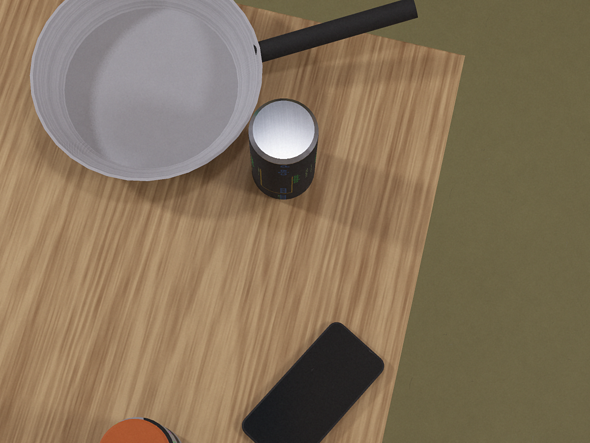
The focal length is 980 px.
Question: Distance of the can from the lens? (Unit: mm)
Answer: 910 millimeters

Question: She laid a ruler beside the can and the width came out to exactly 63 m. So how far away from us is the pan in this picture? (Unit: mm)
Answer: 1055 millimeters

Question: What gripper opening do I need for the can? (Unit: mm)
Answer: I think there's been a mix-up: it looks like 63 millimeters, not 63 m.

